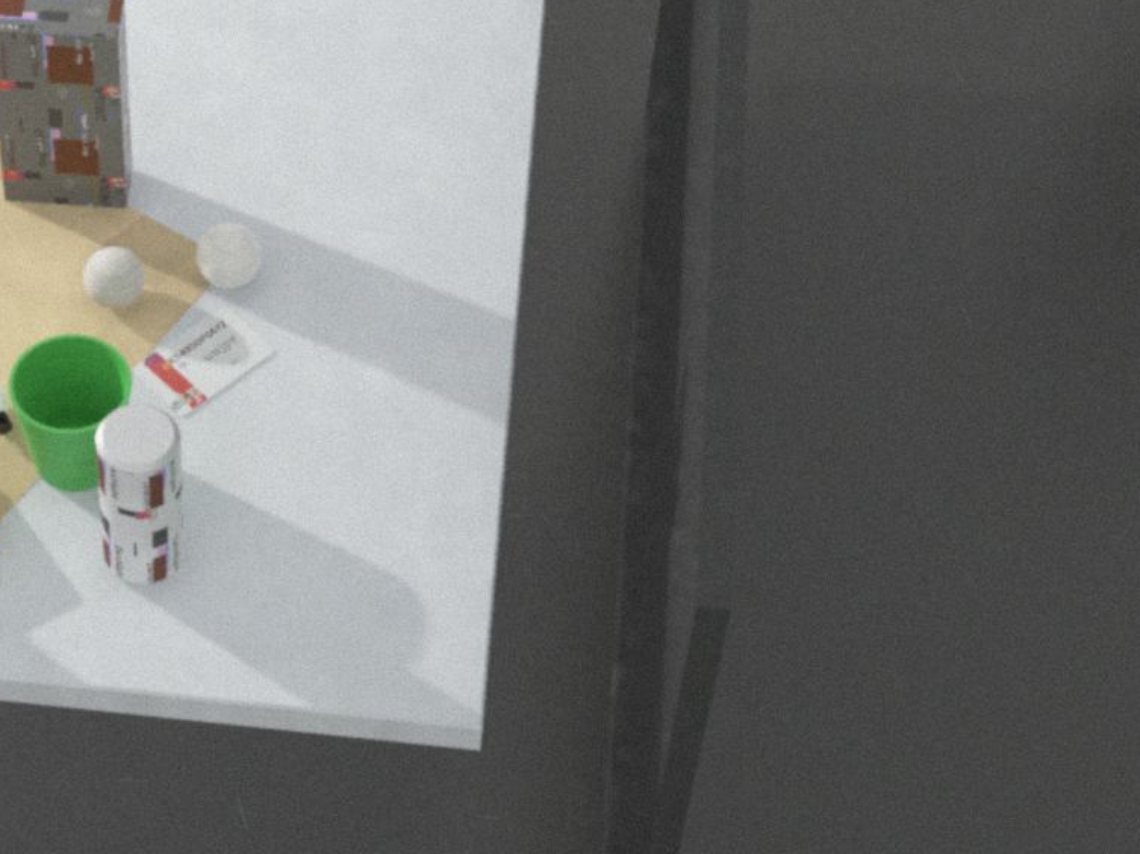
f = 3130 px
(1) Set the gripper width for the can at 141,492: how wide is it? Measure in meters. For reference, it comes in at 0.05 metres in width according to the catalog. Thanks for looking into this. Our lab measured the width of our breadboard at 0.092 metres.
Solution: The true width of the can at 141,492 is 0.05 metres.
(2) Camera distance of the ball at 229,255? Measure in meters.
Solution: The z-distance from the camera to the ball at 229,255 is 2.1 metres.
